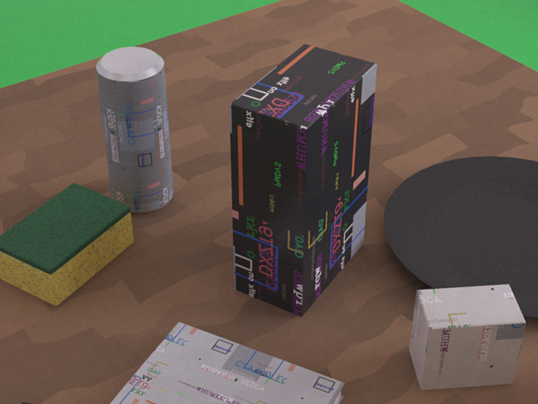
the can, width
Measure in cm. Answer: 5.2
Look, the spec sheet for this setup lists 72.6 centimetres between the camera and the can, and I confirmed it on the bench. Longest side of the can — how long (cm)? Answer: 13.2
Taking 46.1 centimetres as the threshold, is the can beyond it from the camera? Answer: yes
